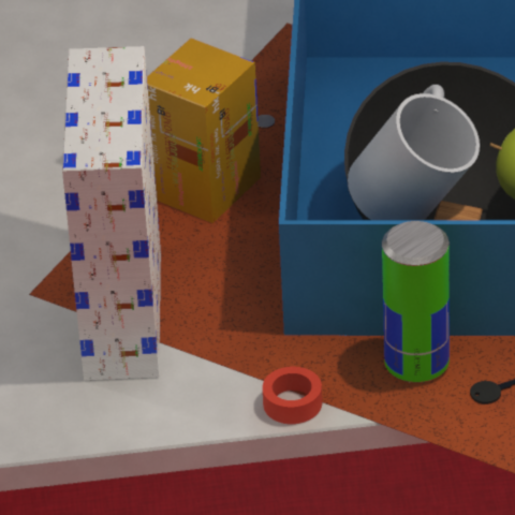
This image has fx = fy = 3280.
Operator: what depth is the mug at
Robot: about 2.64 m
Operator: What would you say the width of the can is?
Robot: about 0.05 m
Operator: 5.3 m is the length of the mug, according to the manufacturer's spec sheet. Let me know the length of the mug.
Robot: It looks closer to 0.12 m, so I'd double-check that 5.3 m.
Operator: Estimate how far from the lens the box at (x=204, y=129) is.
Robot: about 2.75 m
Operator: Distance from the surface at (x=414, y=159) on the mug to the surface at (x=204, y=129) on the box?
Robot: about 0.21 m
